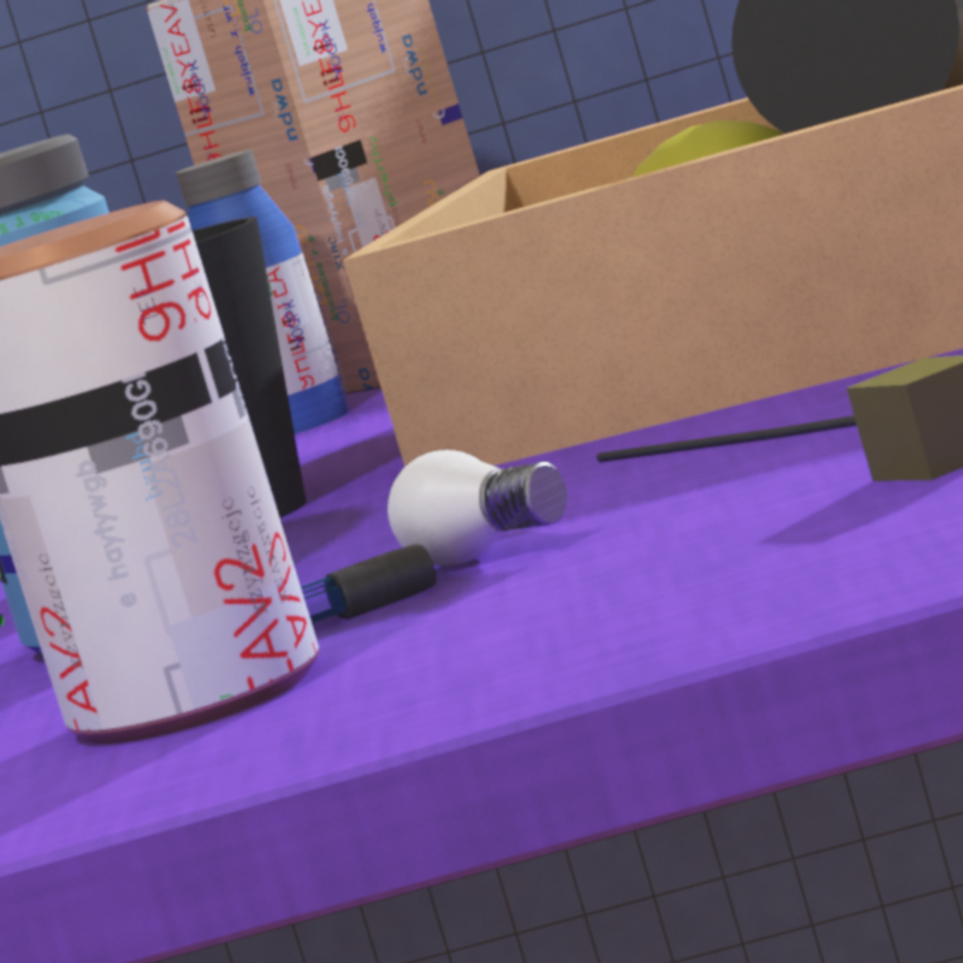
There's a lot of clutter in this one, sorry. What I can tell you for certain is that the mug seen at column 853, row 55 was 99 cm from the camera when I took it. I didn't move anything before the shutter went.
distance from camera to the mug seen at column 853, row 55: 99 cm
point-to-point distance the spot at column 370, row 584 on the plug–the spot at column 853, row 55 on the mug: 27 cm
